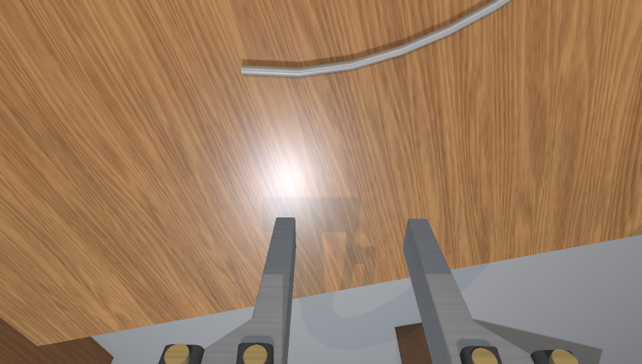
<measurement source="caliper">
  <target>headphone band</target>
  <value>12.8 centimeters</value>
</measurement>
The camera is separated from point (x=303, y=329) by 158 centimeters.
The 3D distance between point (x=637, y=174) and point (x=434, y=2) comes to 25.1 centimeters.
